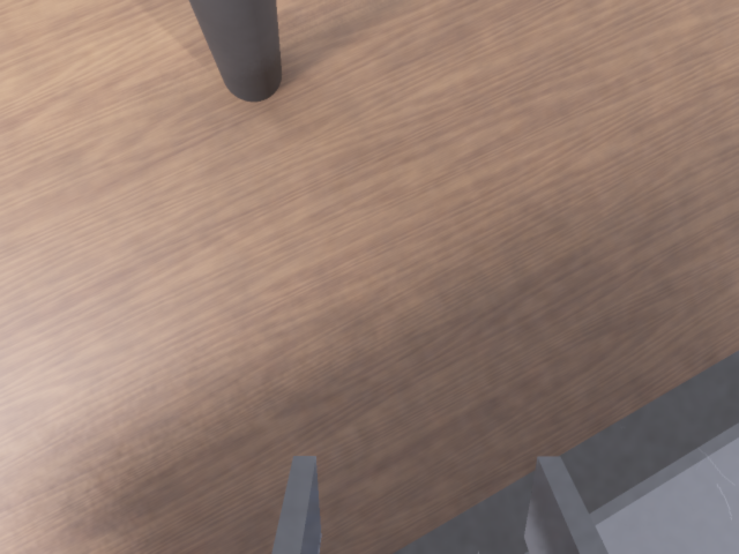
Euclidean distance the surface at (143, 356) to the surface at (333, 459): 34 centimetres
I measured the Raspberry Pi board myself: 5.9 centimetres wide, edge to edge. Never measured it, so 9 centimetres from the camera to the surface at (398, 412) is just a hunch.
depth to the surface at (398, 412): 77 centimetres
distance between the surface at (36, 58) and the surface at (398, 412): 76 centimetres
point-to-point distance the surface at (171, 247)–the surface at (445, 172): 45 centimetres
